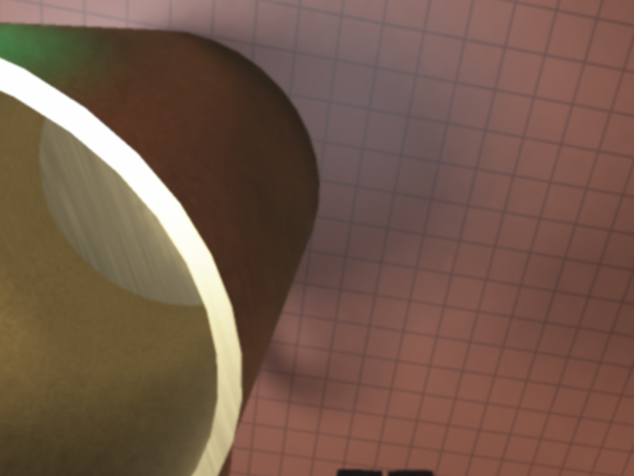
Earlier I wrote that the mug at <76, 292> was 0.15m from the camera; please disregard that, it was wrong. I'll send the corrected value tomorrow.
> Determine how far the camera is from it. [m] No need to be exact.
About 0.17m
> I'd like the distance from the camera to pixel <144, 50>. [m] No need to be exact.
About 0.11m
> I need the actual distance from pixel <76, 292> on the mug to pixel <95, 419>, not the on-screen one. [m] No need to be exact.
About 0.05m
